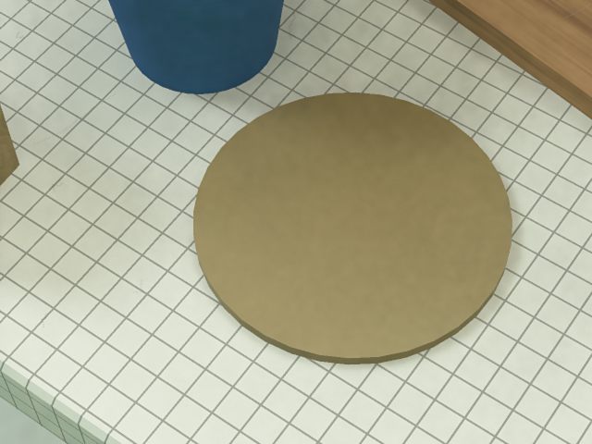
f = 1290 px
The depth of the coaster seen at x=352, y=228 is 0.393 m.
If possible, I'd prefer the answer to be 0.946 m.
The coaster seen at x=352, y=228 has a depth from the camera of 0.393 m.
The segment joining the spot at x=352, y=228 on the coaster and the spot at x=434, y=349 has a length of 0.046 m.
